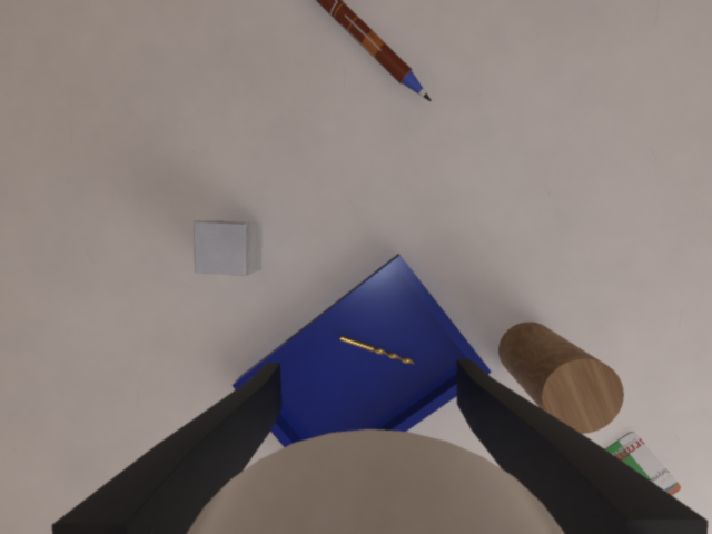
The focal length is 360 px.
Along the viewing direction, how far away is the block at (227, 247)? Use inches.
8.3 in
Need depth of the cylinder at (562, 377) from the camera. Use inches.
6.9 in
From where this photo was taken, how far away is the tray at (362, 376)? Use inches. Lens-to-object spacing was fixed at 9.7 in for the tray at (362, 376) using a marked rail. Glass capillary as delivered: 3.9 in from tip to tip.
9.7 in
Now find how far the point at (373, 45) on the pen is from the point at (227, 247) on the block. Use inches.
5.8 in
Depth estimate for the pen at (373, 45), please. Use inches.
8.4 in
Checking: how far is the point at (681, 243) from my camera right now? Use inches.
8.9 in
